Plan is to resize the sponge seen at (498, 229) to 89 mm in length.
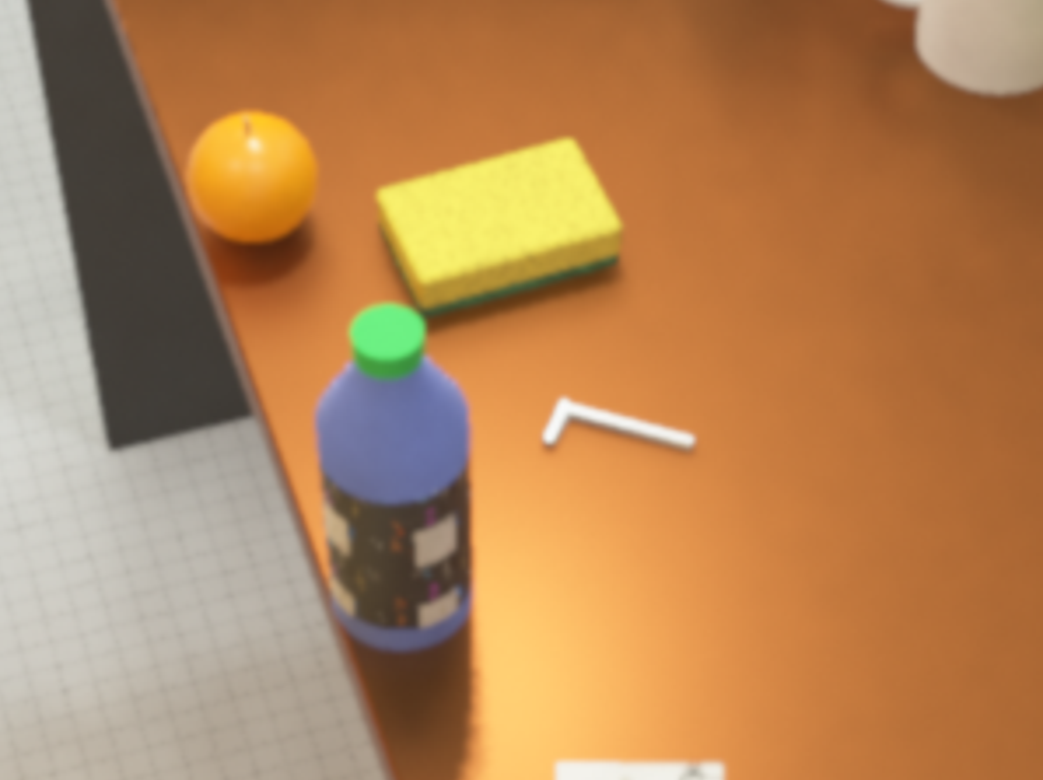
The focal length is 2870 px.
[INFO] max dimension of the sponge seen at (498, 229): 109 mm
